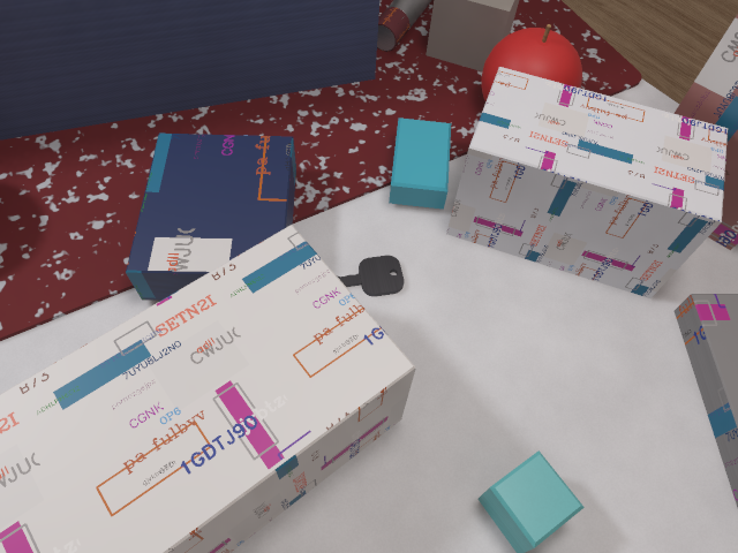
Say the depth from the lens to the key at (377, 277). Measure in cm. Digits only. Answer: 32.1
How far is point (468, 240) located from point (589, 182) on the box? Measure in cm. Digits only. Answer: 8.3
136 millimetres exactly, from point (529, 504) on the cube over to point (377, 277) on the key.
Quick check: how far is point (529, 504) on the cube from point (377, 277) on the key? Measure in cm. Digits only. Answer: 13.6
